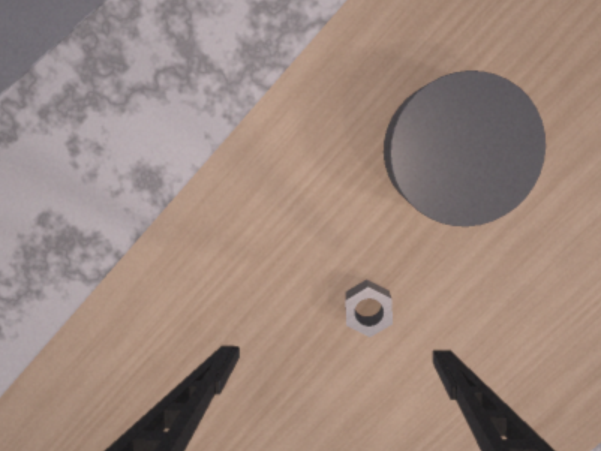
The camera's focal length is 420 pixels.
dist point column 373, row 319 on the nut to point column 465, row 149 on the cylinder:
0.081 m
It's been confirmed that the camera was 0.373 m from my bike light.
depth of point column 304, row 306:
0.187 m
